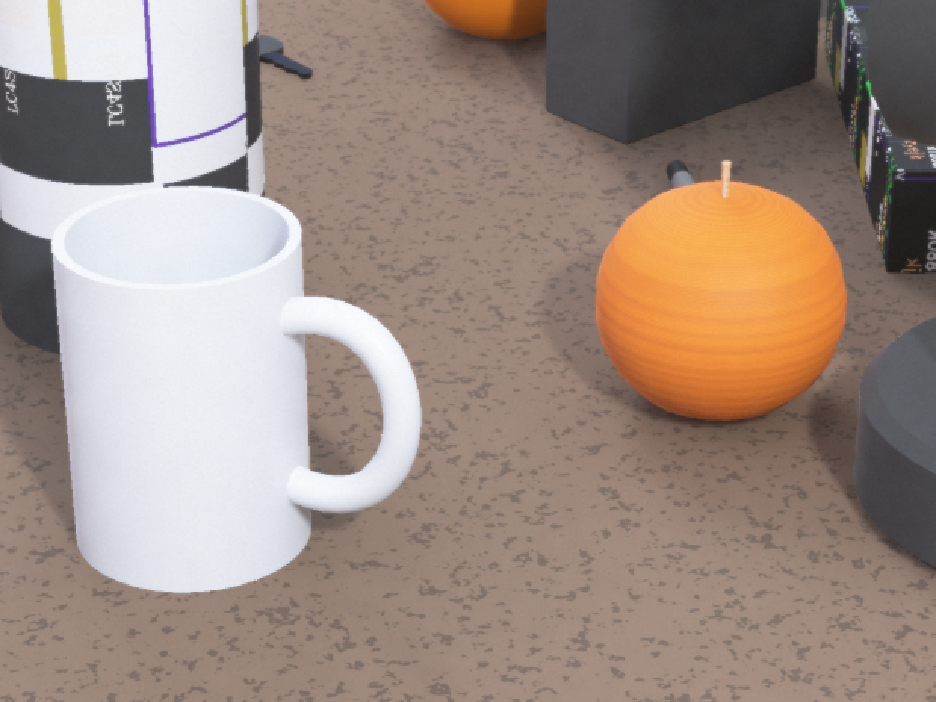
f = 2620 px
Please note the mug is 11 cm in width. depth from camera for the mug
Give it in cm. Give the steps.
Actual size = 11.0 cm (your figure)
Endpoints: (66, 399), (409, 370)
Size in the image = sqrt((409 - 66)^2 + (399 - 370)^2) = 344 px
Depth = focal length * actual size / size in the image = 2620 * 11.0 / 344 = 83.8 cm
